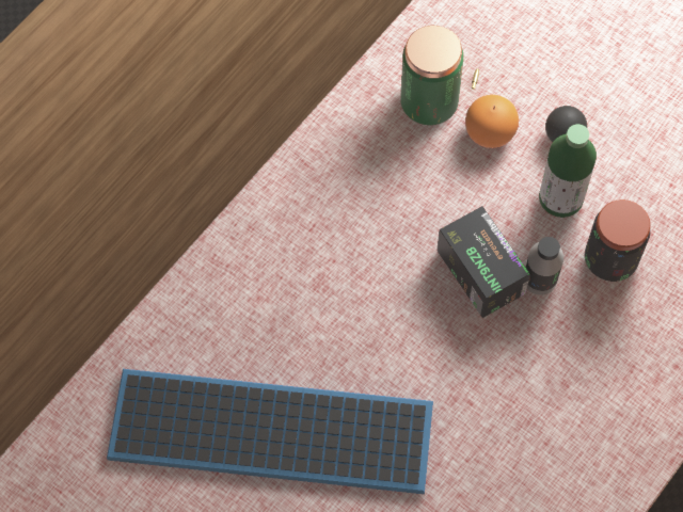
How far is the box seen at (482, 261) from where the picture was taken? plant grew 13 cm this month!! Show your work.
Real size ≈ 13.9 cm
Edges: (455, 221), (510, 302)
Size in pixels = √((510 − 455)² + (302 − 221)²) = 98 px
Focal length ≈ 1570 px
Depth = focal length × real size ÷ size in pixels = 1570 × 13.9 ÷ 98 = 222.7 cm
